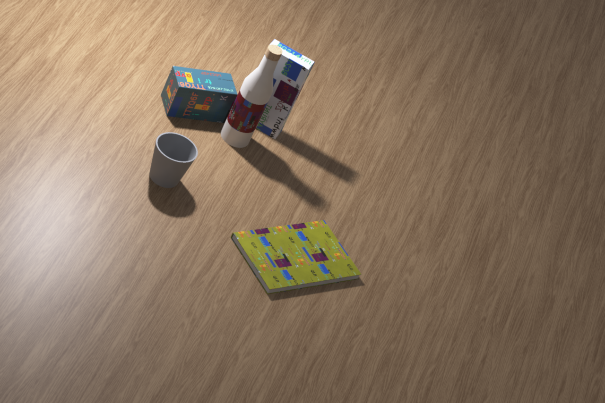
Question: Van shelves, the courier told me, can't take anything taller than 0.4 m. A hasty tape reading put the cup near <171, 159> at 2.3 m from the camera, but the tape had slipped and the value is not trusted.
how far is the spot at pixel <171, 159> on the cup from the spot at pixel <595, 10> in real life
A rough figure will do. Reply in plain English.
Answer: That's roughly 1.6 m.

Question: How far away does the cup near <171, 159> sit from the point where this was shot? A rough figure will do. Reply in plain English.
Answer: It's 3.2 m away.

